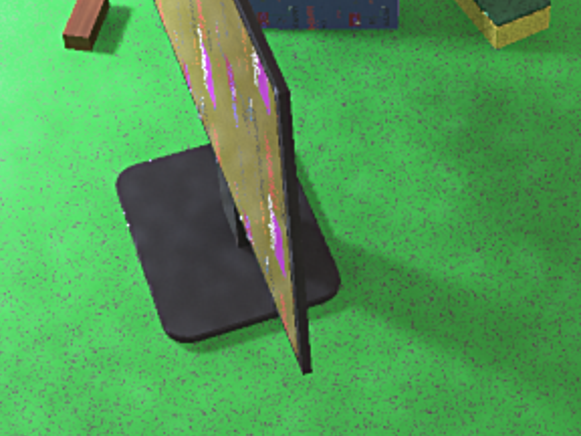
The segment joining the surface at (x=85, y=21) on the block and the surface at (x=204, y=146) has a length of 0.2 m.
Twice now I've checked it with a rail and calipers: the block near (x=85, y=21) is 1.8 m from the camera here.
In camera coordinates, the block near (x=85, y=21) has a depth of 1.8 m.
